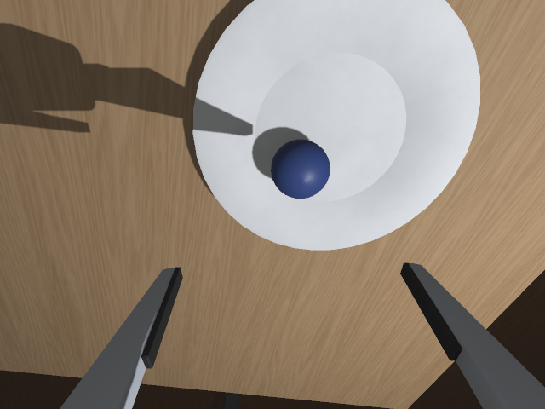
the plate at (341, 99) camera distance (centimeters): 20.2
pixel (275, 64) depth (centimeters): 18.6
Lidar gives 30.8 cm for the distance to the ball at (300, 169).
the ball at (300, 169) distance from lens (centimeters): 30.8
